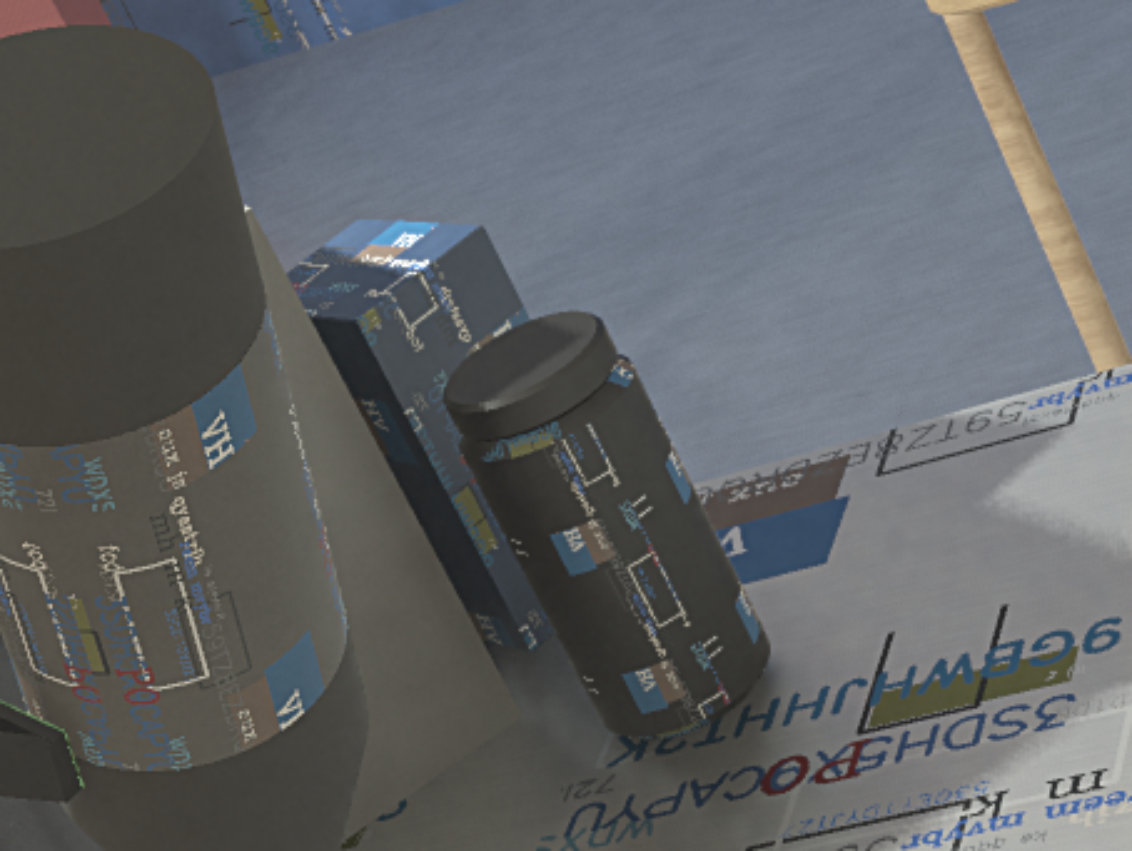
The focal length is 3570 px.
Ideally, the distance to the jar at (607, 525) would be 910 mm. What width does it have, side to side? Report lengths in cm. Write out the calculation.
Depth ~ 122.2 cm
Endpoints: (522, 570), (692, 485)
Size in pixels = sqrt((692 - 522)**2 + (570 - 485)**2) = 190 px
Actual size = depth * size in pixels / focal length = 122.2 * 190 / 3570 = 6.5 cm
